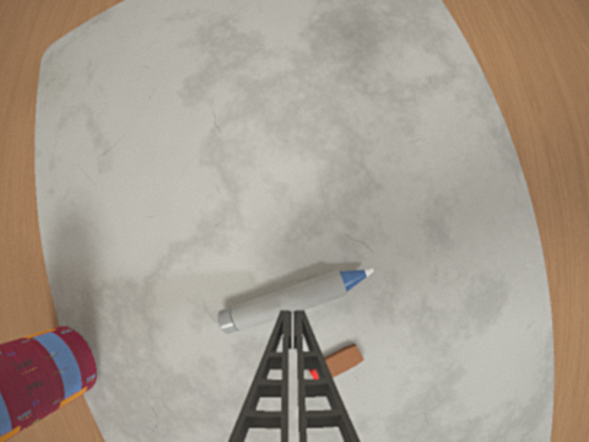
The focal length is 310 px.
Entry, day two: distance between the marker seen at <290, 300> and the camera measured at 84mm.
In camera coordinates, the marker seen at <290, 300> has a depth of 84mm.
